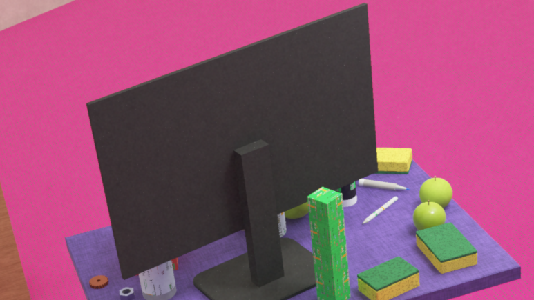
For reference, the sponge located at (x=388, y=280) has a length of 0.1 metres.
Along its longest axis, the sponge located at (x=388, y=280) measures 0.1 metres.
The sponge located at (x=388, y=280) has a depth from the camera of 1.99 metres.
